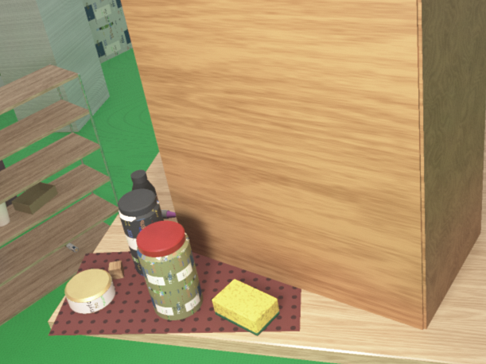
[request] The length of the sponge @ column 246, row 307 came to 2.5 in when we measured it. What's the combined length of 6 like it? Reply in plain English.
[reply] Going by the figure you gave, it's 15 in.
